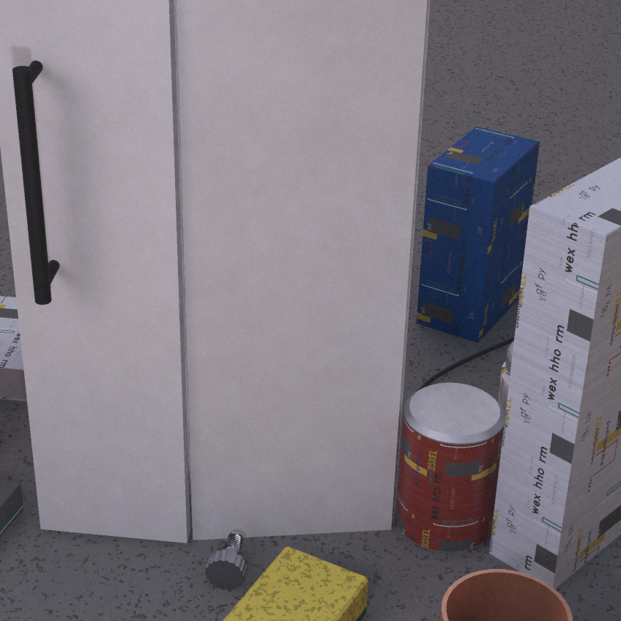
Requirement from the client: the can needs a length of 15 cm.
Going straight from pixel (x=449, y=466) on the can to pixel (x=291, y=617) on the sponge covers 16 cm.
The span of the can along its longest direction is 12.6 cm.
